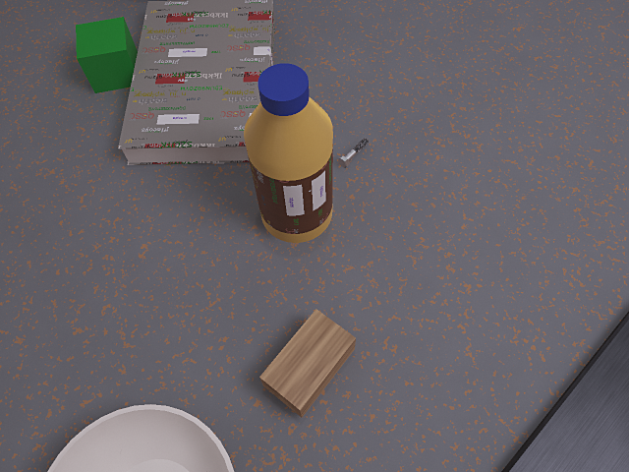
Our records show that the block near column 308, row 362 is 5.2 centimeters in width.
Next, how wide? 5.2 centimeters
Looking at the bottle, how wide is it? about 7.7 centimeters
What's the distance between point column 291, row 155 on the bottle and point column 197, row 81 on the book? about 27 centimeters
